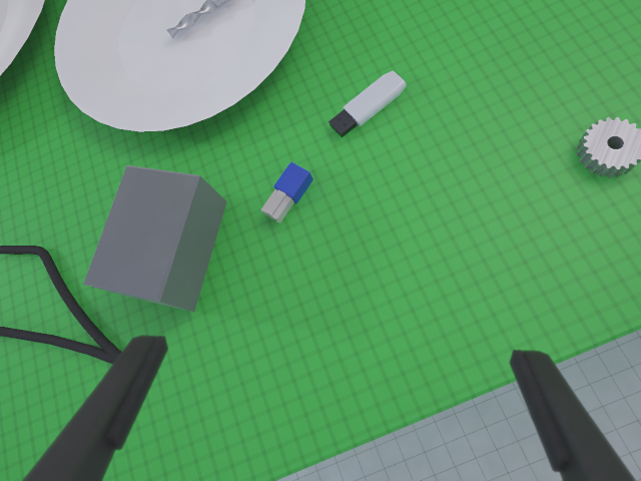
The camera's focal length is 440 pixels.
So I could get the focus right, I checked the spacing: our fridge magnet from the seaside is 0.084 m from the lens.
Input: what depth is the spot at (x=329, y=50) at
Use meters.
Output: 0.285
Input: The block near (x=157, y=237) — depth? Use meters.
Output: 0.223
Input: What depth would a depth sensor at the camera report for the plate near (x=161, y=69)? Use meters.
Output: 0.301
